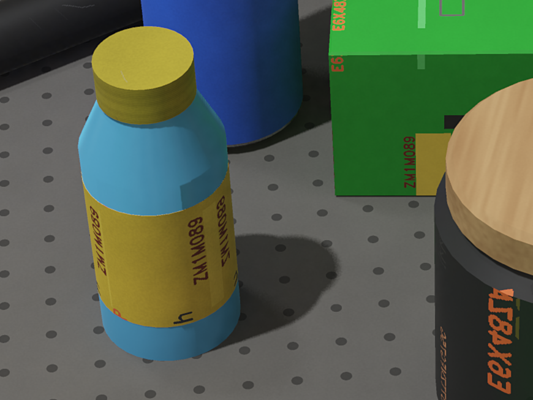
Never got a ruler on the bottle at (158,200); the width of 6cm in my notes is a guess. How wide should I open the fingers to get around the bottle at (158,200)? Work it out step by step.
Depth ≈ 72.0 cm
Endpoints: (85, 202), (229, 184)
Apparent size = √((229 - 85)² + (202 - 184)²) = 145 px
Focal length ≈ 2380 px
Actual size = depth · apparent size / focal length = 72.0 · 145 / 2380 = 4.4 cm
